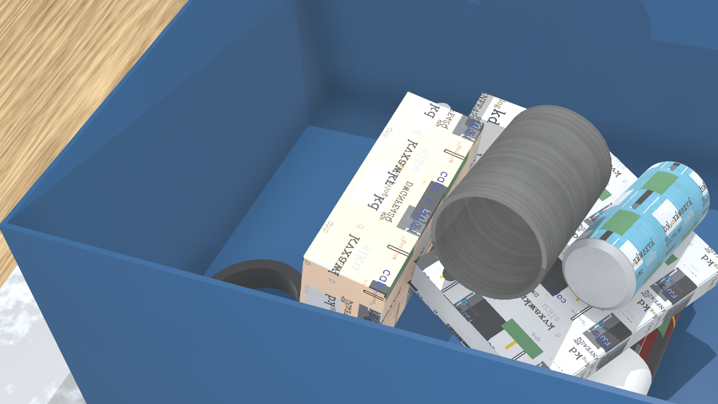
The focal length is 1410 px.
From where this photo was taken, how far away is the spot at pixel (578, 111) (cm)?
118 centimeters
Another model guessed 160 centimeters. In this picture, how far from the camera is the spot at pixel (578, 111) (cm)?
118 centimeters
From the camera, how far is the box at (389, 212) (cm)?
95 centimeters
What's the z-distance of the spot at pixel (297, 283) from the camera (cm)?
111 centimeters
